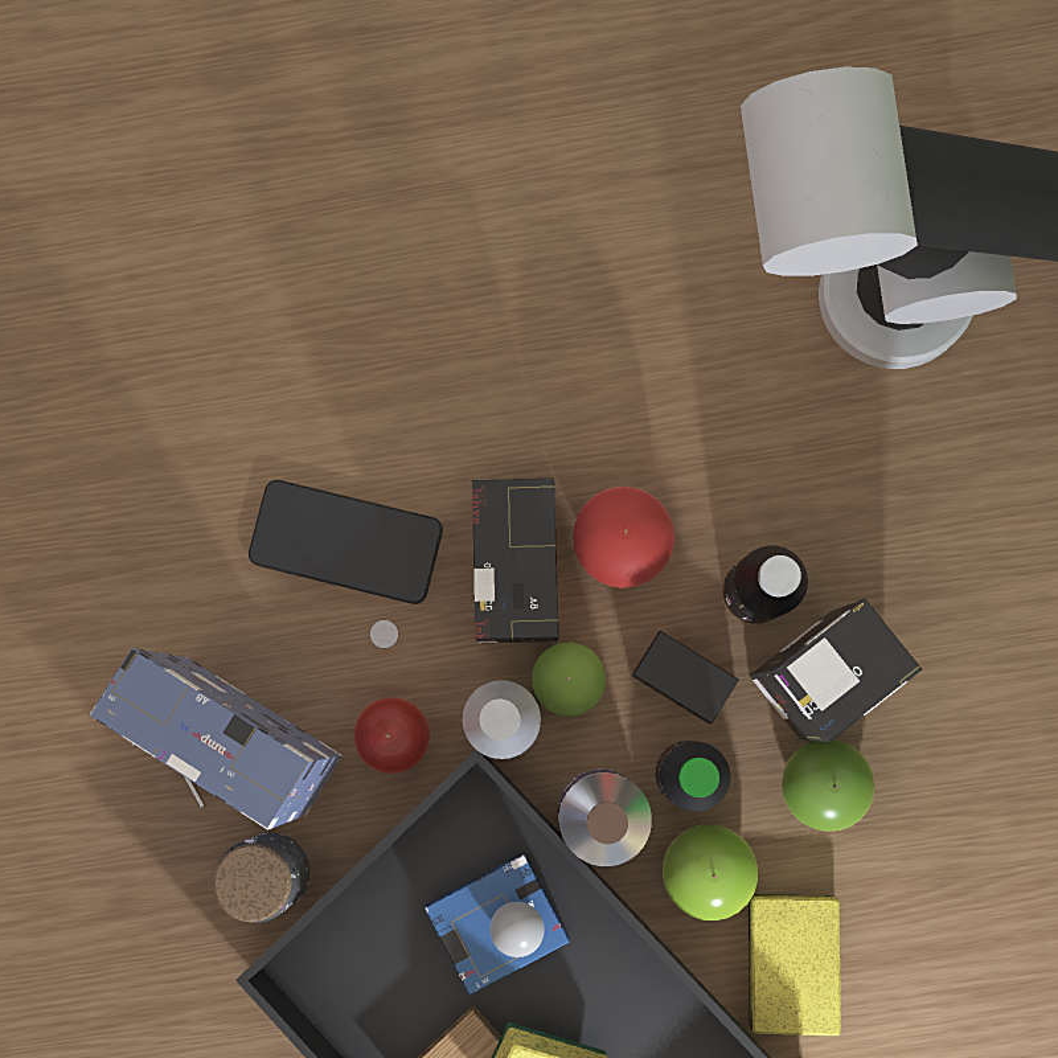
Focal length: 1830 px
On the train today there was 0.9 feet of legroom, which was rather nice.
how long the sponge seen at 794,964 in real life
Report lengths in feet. 0.4 feet
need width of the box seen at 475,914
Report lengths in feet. 0.3 feet
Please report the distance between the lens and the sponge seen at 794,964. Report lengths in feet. 4.8 feet
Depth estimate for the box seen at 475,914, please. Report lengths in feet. 4.8 feet
